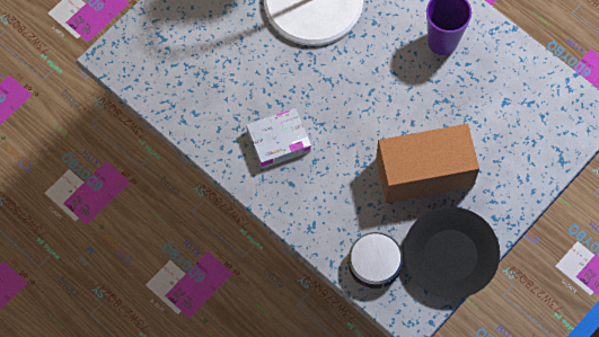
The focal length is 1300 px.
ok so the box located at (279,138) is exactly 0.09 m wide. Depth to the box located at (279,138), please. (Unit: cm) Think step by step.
Actual span ~ 9.0 cm (as stated)
Opposite edges: (252, 147), (303, 129)
Span in pixels = sqrt((303 - 252)**2 + (147 - 129)**2) = 54 px
Depth = focal length * actual span / span in pixels = 1300 * 9.0 / 54 = 216.7 cm
